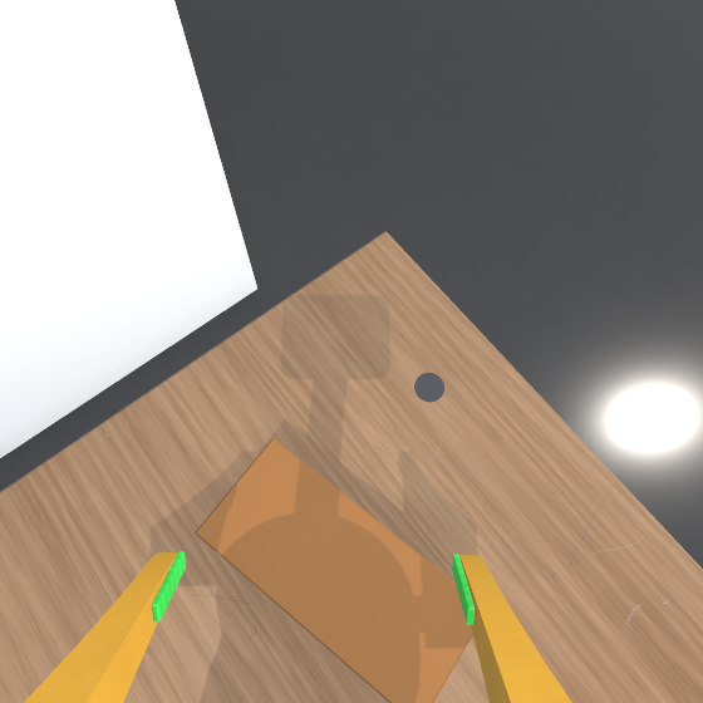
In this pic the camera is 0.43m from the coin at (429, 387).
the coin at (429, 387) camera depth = 0.43m.
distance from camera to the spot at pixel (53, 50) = 0.56m.
